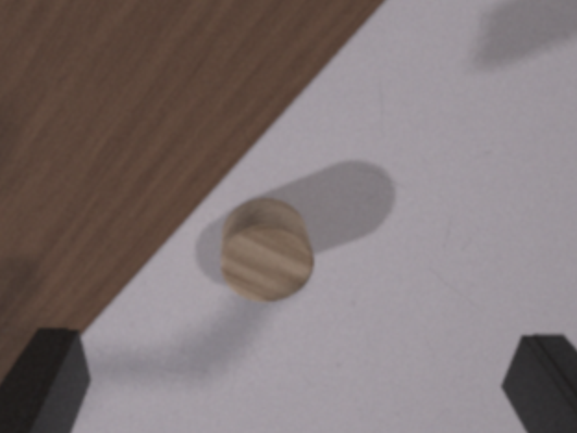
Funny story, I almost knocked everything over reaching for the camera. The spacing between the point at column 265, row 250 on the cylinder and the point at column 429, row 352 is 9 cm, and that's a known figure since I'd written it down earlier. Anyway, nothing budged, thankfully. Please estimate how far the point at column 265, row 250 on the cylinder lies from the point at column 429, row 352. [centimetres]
9
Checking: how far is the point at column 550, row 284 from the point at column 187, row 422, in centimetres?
14.9
